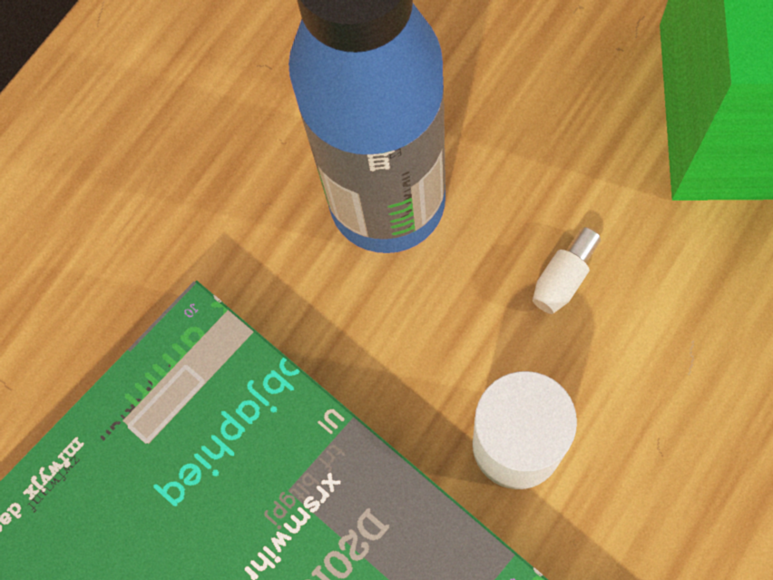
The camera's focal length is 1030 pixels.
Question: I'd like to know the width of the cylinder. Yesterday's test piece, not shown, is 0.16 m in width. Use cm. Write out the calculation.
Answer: Depth ≈ 32.8 cm
Edge pixels: (475, 424), (573, 436)
Size in the image = √((573 - 475)² + (436 - 424)²) = 99 px
Physical size = depth × size in the image / focal length = 32.8 × 99 / 1030 = 3.2 cm
